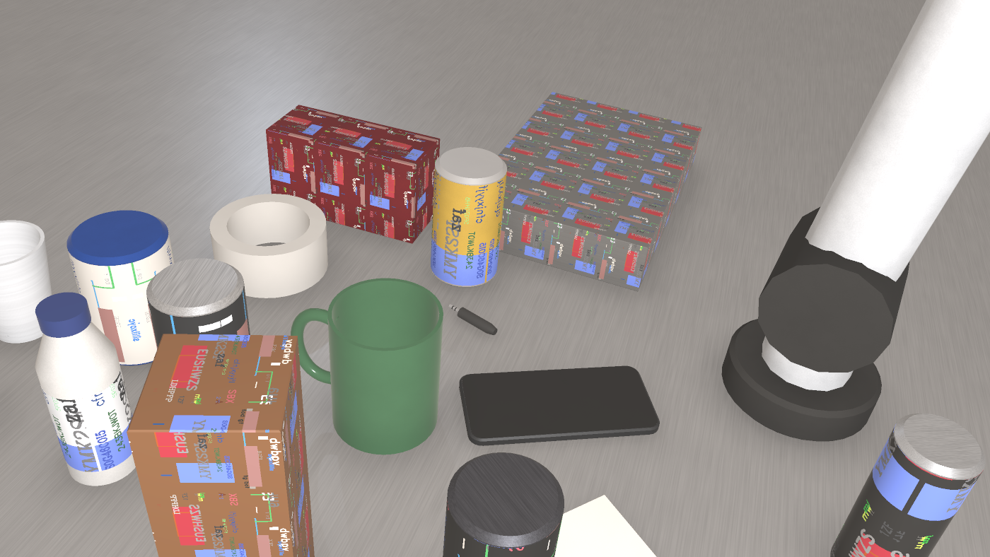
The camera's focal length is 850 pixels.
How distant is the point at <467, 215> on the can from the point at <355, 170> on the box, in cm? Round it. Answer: 15
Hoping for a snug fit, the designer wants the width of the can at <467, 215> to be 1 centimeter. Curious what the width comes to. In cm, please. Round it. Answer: 6
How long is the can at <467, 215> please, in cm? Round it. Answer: 13
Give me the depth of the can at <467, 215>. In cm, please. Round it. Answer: 77
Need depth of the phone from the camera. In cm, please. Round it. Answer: 69
